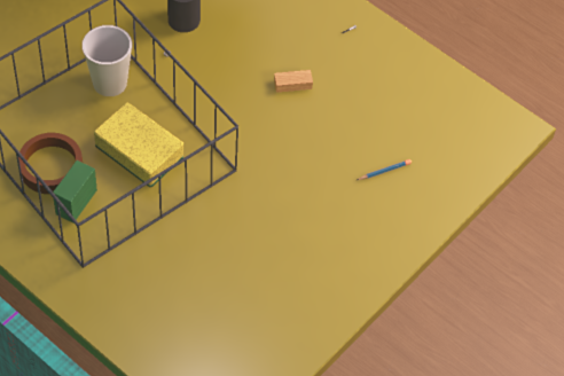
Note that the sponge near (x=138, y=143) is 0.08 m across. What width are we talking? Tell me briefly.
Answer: 0.08 m
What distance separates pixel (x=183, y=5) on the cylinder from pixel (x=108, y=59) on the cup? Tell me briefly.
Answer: It comes to 0.14 m.
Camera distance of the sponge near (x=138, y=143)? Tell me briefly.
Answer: Depth: 2.17 m.
